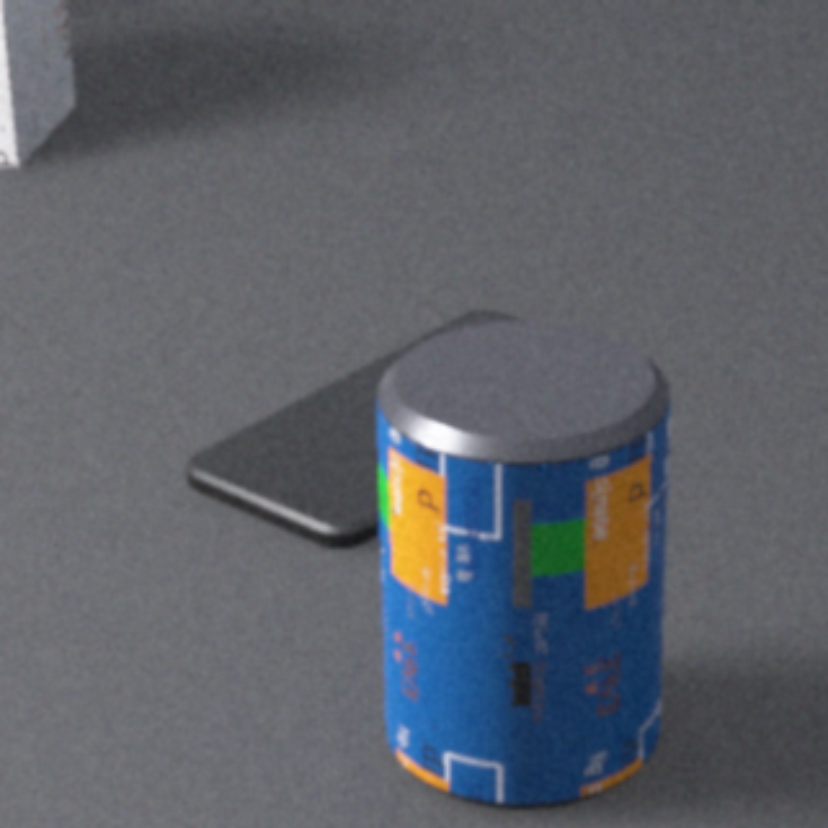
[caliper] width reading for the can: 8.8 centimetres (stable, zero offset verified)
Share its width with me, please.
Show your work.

True size ~ 8.8 cm, as given
So the width is 8.8 cm.
